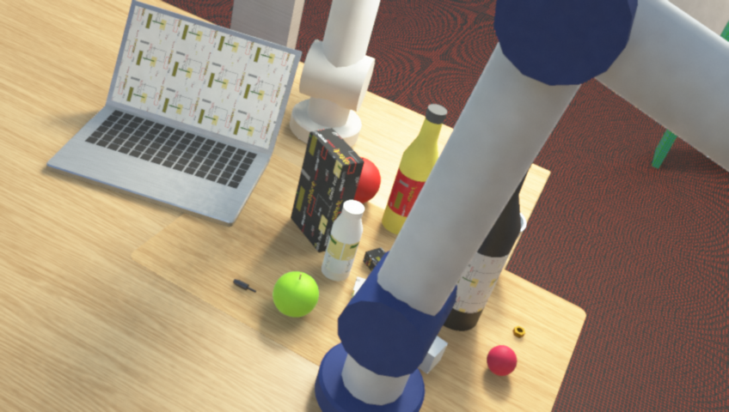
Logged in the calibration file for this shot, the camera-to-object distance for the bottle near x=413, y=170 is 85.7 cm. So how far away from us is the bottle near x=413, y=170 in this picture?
85.7 cm.
